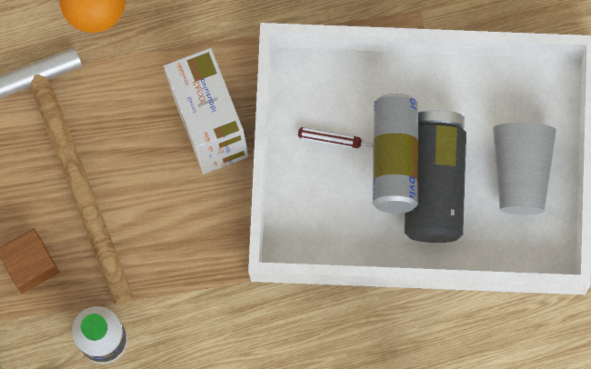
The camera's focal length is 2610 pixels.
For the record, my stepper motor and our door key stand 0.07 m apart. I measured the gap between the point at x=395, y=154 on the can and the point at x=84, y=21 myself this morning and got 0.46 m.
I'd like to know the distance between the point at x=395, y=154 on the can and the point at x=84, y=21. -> 0.46 m.
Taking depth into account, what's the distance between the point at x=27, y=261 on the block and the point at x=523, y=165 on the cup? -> Approximately 0.66 m.
